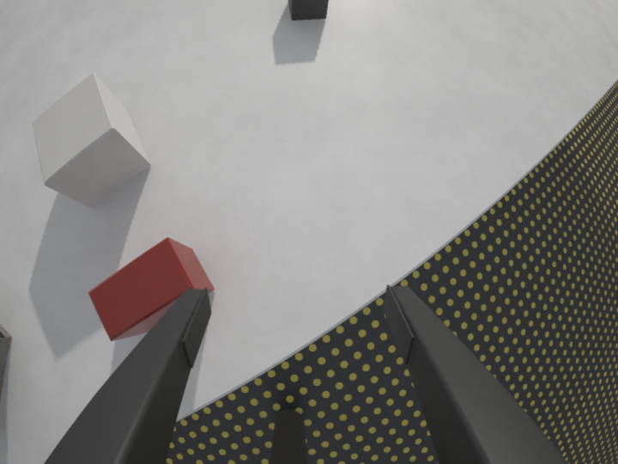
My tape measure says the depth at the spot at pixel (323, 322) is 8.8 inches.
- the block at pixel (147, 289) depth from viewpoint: 6.7 inches.
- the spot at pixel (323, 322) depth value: 8.8 inches.
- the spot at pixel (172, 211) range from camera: 9.2 inches.
